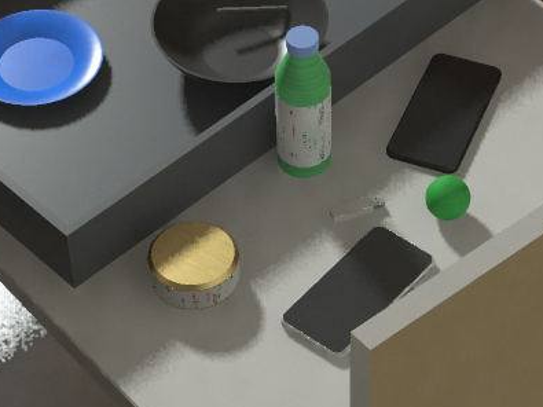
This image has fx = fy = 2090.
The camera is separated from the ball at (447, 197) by 6.4 ft.
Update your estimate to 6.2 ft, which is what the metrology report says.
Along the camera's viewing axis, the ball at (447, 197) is 6.2 ft out.
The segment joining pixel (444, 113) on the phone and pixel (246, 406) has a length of 1.3 ft.
